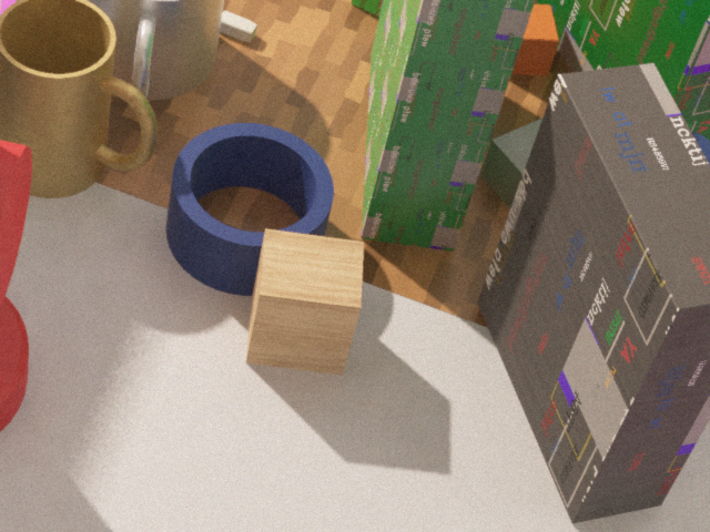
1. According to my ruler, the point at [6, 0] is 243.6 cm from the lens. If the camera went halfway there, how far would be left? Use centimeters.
121.8 cm
